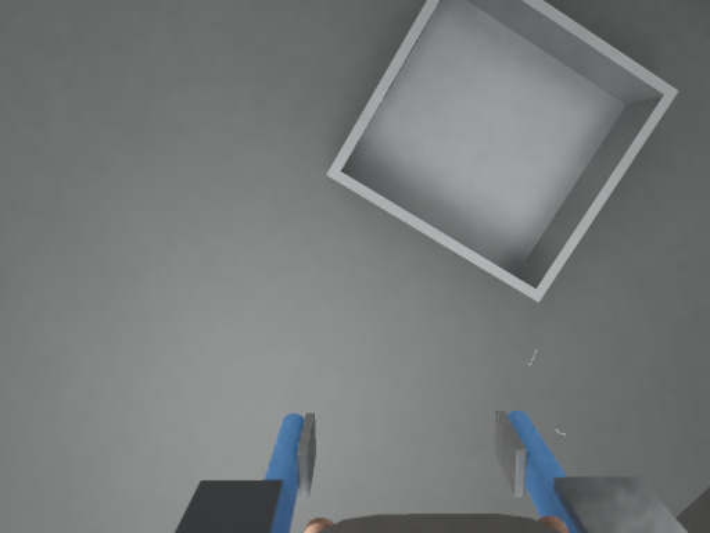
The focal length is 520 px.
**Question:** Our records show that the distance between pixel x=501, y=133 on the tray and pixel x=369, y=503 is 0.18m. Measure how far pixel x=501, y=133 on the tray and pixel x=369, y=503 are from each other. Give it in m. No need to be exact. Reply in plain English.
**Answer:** The direct distance between pixel x=501, y=133 on the tray and pixel x=369, y=503 works out to 0.18m.

